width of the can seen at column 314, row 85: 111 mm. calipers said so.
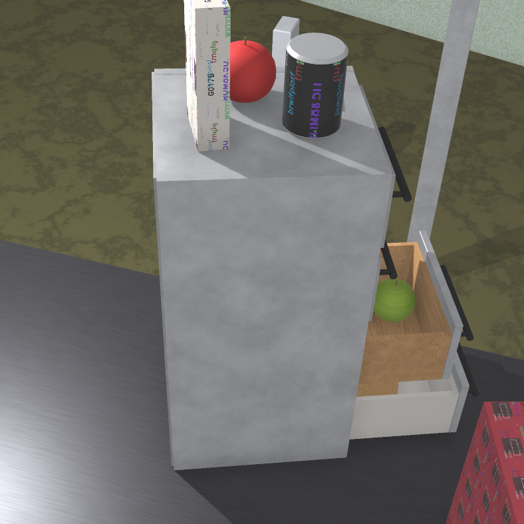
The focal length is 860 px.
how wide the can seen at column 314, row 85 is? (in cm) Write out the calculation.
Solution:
Physical span = 11.1 cm (as stated)
There's nothing to calculate: the width is 11.1 cm.
